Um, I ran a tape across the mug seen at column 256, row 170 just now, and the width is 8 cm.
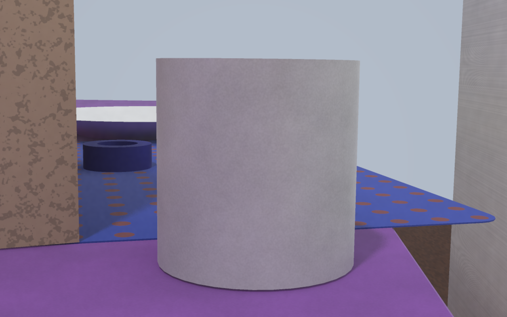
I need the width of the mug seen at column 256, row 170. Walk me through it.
Real size = 8.0 cm (from the question)
There's nothing to calculate: the width is 8.0 cm.
